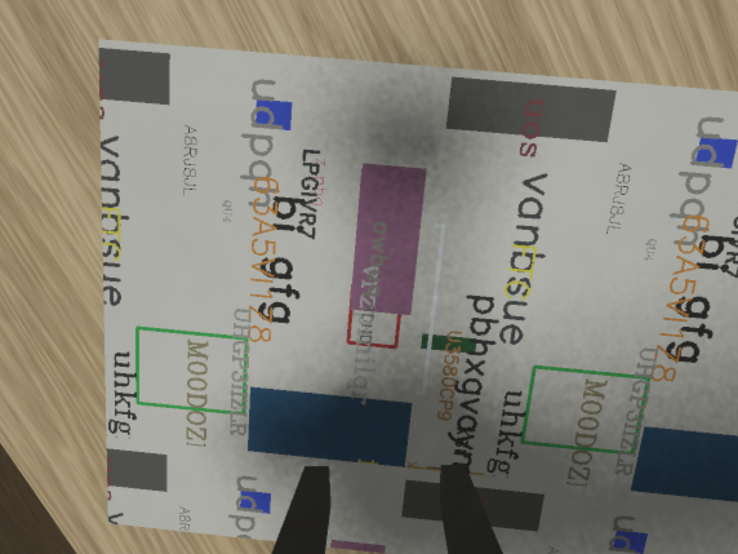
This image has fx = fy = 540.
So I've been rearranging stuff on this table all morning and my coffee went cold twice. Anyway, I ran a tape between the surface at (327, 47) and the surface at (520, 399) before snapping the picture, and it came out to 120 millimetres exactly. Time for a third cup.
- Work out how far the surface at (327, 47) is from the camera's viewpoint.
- 151 millimetres
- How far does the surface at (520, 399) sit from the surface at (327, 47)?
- 120 millimetres
